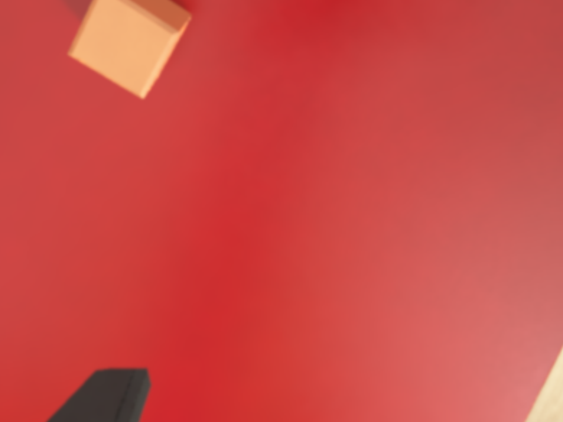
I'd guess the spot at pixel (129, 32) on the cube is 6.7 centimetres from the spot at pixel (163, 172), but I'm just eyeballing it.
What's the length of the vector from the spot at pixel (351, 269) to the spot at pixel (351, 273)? From the spot at pixel (351, 269) to the spot at pixel (351, 273) it is 0.2 centimetres.
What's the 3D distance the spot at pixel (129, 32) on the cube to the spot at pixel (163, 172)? Between the spot at pixel (129, 32) on the cube and the spot at pixel (163, 172), the distance is 6.2 centimetres.
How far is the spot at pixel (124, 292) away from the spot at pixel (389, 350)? The spot at pixel (124, 292) and the spot at pixel (389, 350) are 11.7 centimetres apart.
